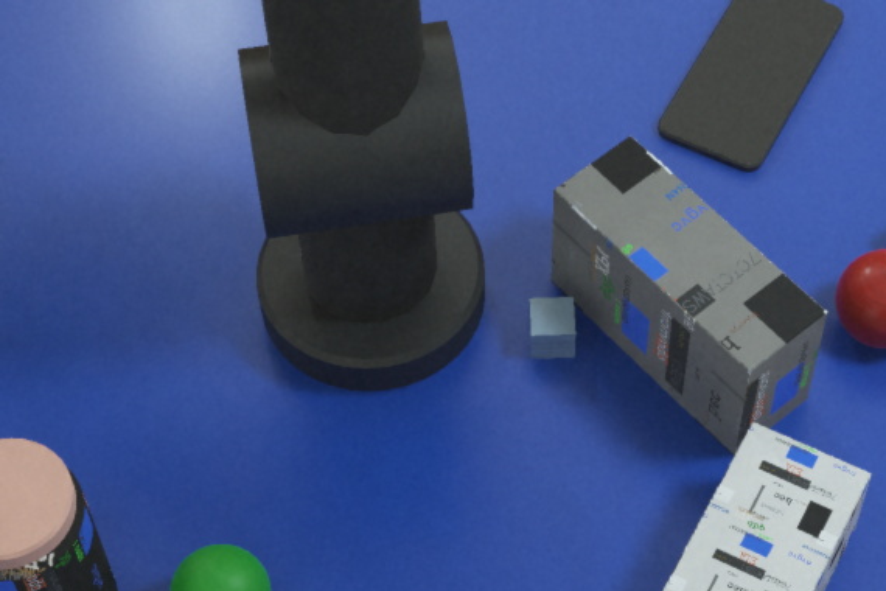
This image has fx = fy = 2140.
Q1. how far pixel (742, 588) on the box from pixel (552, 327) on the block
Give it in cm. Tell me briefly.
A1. My estimate is 22.2 cm.

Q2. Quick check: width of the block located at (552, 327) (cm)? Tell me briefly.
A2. roughly 2.6 cm

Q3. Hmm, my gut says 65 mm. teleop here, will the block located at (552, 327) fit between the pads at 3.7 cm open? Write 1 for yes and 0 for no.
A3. 1

